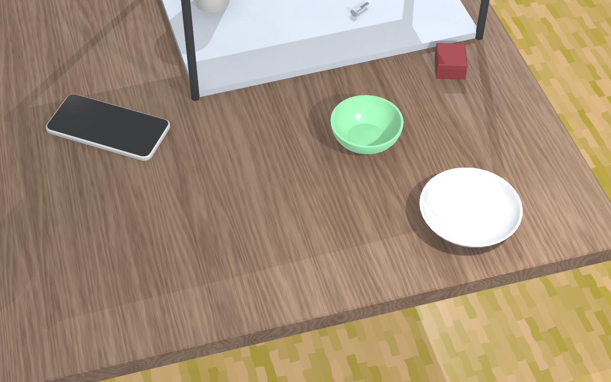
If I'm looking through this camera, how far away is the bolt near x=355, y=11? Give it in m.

1.59 m

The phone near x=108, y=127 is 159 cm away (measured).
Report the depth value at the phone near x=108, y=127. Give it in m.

1.59 m

